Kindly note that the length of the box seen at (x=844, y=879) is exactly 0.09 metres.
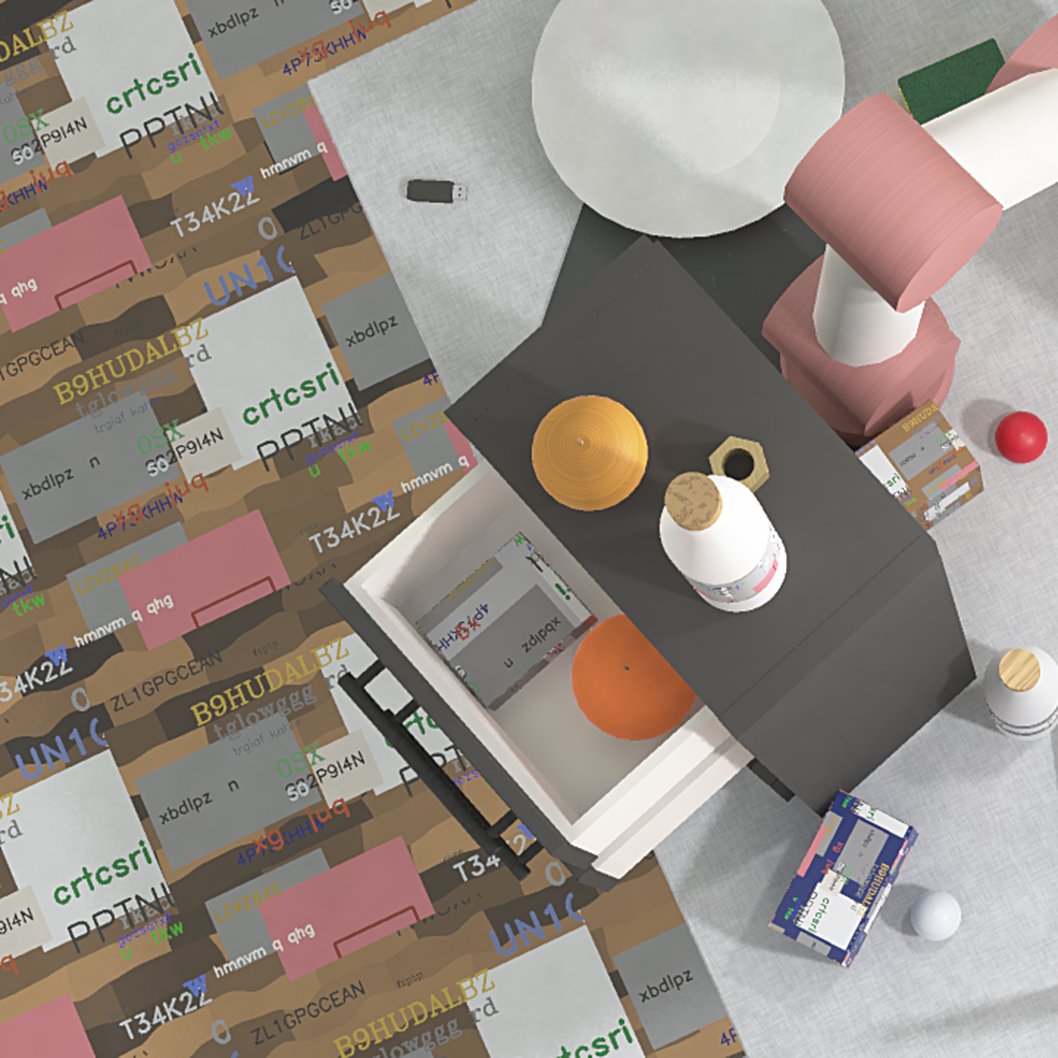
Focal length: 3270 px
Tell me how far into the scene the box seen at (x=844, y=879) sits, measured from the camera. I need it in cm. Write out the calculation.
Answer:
True size ~ 9.0 cm (as stated)
Edges: (809, 947), (879, 810)
Apparent size = sqrt((879 - 809)**2 + (947 - 810)**2) = 154 px
Depth = focal length * true size / apparent size = 3270 * 9.0 / 154 = 191.1 cm
